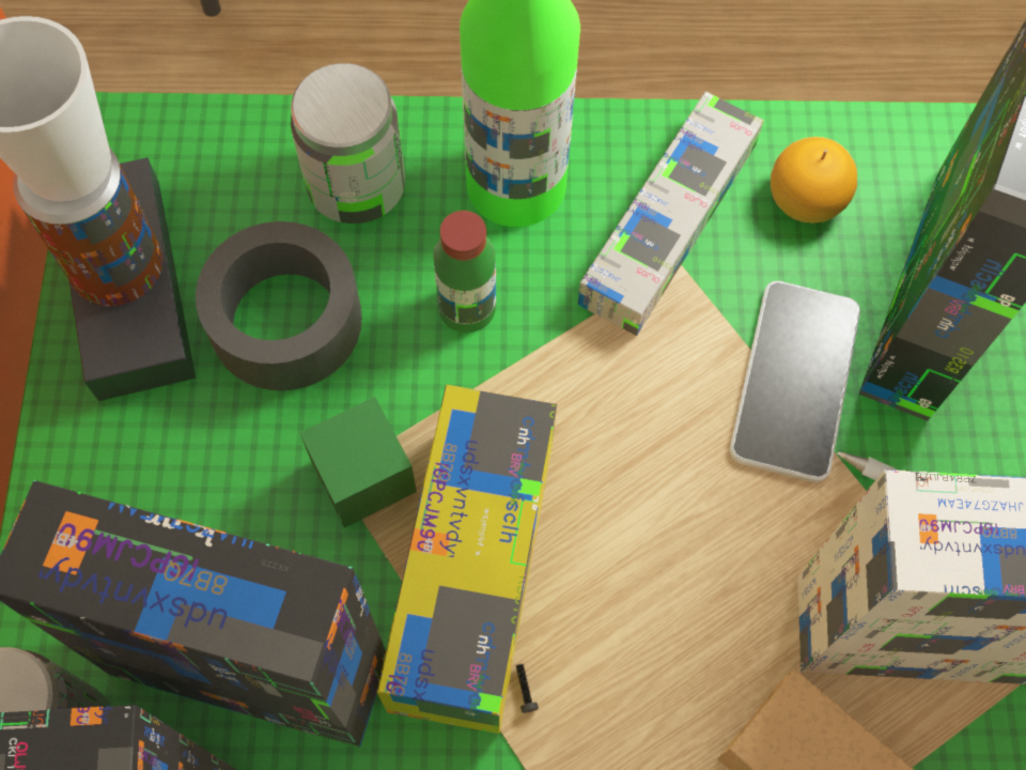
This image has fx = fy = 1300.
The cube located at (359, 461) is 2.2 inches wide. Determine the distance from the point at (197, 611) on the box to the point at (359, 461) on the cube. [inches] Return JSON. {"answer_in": 8.8}
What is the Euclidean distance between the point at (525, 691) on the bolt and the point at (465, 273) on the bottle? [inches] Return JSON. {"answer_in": 10.7}
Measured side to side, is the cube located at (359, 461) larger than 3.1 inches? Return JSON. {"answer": false}
